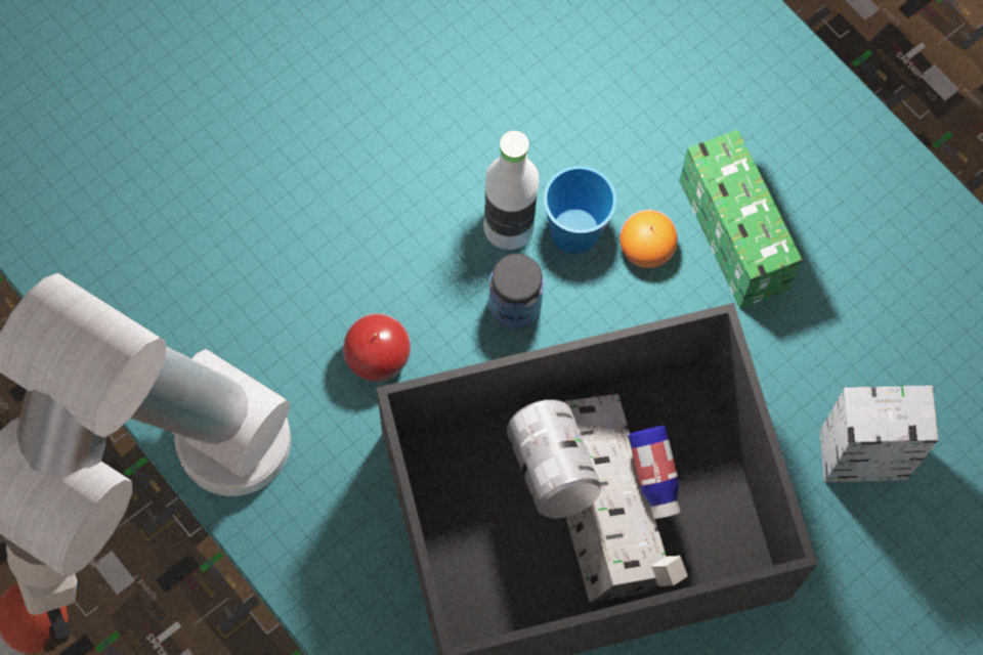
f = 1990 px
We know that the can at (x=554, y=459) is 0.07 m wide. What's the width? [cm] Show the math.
True size ~ 7.0 cm, as given
There's nothing to calculate: the width is 7.0 cm.
